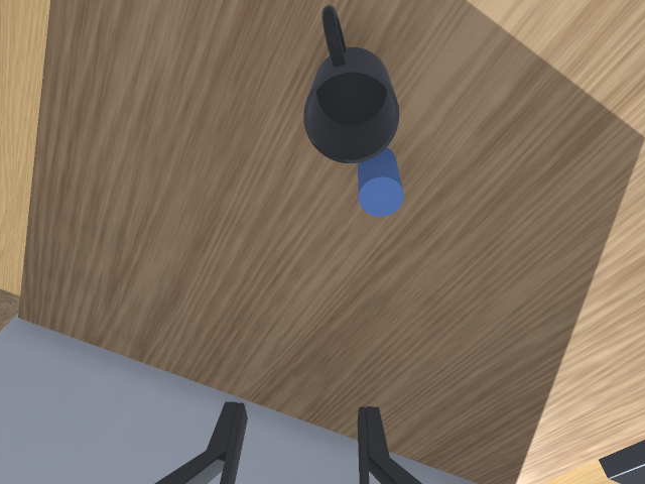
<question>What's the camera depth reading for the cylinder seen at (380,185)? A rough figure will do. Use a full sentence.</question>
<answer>The camera sees the cylinder seen at (380,185) at a depth of 32 centimeters.</answer>
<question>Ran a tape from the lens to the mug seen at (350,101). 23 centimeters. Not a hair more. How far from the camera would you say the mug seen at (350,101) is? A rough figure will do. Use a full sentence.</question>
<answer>The camera is separated from the mug seen at (350,101) by 23 centimeters.</answer>
